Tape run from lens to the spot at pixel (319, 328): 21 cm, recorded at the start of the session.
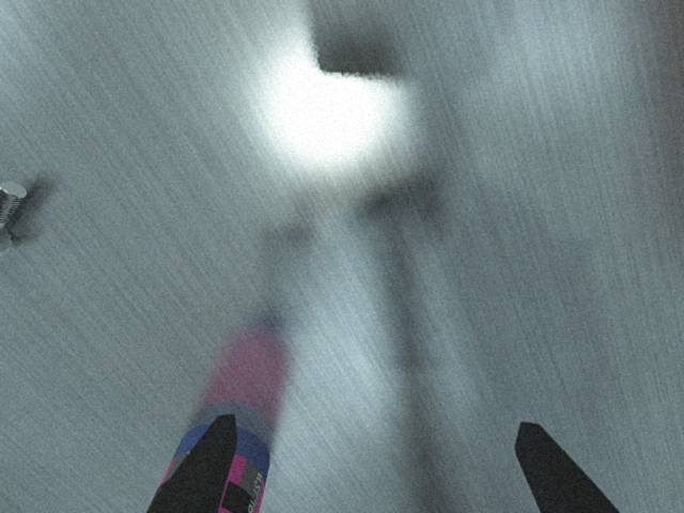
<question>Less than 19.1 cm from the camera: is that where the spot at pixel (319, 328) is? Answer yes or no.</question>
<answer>No</answer>
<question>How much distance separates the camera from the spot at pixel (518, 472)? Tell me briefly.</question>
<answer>That's 24.8 cm.</answer>
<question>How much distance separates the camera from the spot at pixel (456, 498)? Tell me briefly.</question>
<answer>26 cm.</answer>
